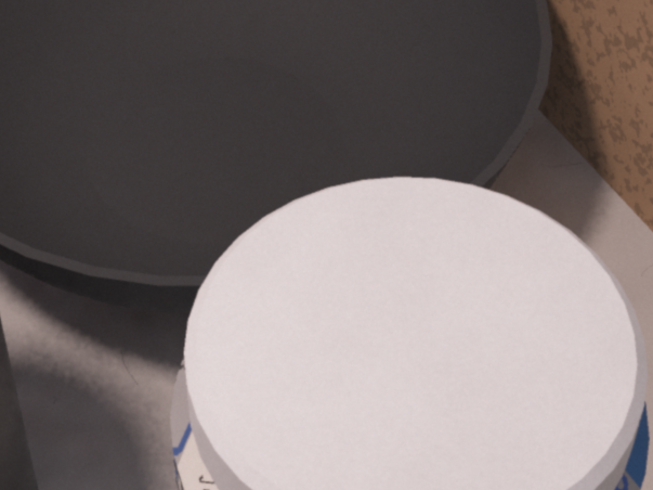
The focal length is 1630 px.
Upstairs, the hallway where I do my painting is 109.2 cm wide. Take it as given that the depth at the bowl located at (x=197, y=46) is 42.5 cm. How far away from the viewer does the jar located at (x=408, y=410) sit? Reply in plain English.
The z-distance from the camera to the jar located at (x=408, y=410) is 20.9 cm.
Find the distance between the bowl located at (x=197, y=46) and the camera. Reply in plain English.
The camera is separated from the bowl located at (x=197, y=46) by 42.5 cm.
